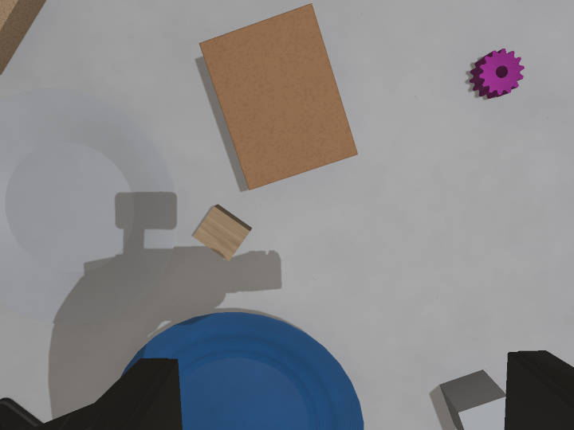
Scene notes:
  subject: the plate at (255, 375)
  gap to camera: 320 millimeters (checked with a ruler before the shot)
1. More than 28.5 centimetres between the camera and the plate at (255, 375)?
yes
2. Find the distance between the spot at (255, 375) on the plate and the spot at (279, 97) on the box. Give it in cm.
22 centimetres
